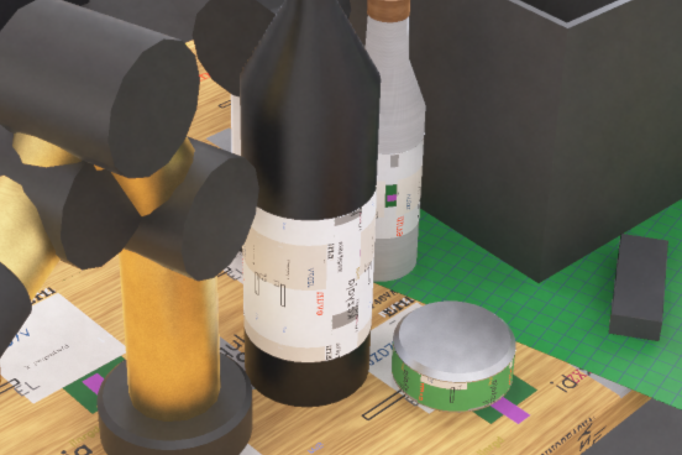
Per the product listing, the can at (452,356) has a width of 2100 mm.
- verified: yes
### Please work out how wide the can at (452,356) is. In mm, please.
Roughly 82 mm. The 2100 mm figure must have the wrong number or unit.

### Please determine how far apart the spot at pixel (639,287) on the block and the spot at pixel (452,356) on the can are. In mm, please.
177 mm.

